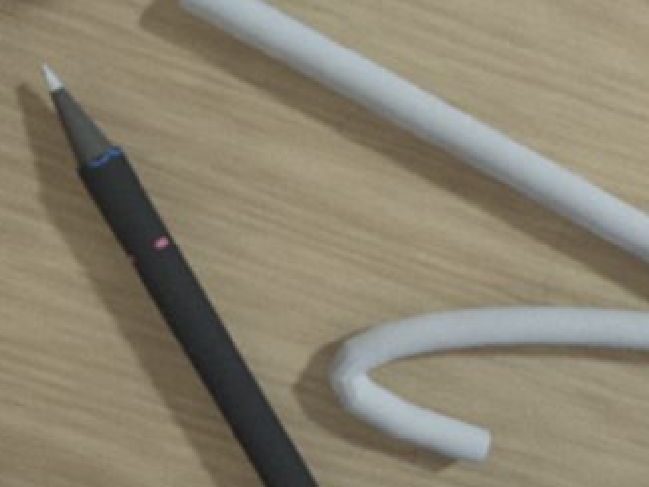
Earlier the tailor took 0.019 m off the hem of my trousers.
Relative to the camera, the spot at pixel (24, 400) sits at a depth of 0.15 m.
